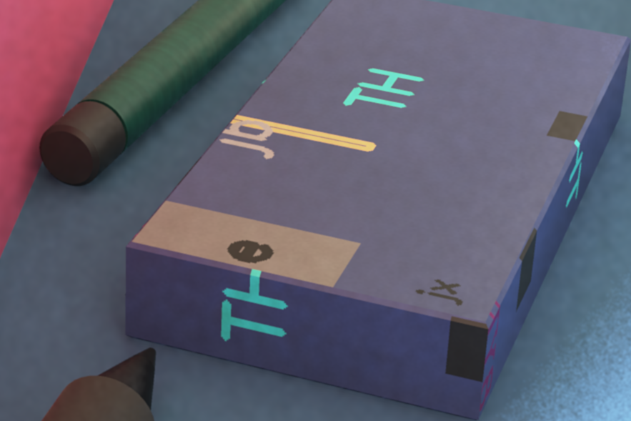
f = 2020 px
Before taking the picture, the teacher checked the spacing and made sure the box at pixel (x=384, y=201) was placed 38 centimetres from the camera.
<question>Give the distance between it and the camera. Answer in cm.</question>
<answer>38 centimetres.</answer>
